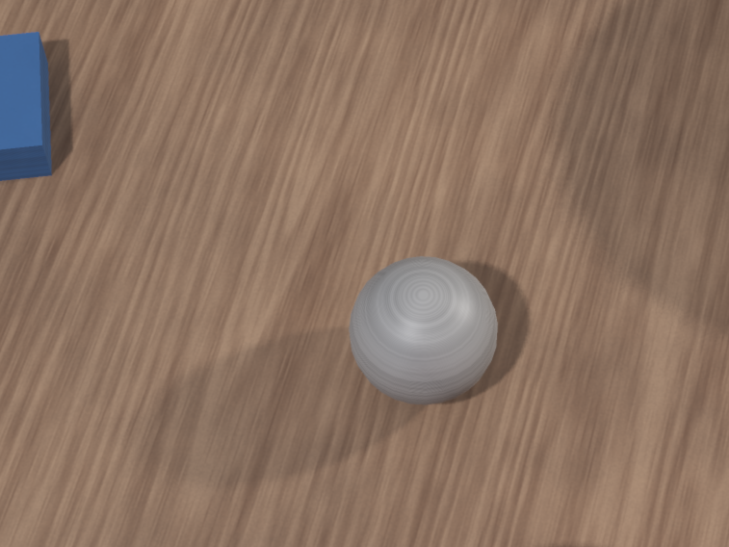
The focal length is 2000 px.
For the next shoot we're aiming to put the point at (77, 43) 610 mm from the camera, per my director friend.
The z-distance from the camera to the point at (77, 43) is 611 mm.
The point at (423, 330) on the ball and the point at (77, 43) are 164 mm apart.
